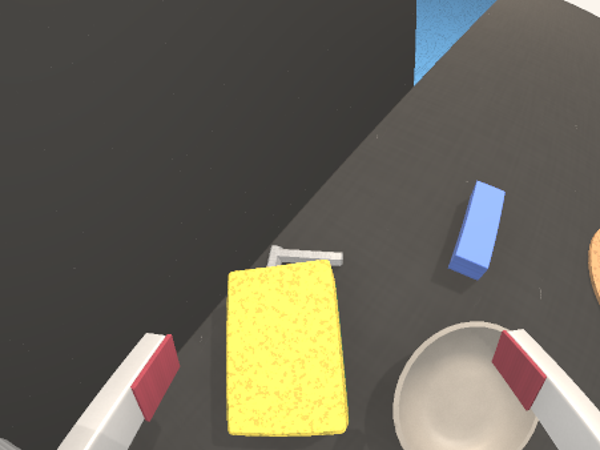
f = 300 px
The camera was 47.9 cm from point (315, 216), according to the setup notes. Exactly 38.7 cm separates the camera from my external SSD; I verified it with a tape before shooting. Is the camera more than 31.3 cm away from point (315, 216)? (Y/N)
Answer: Y
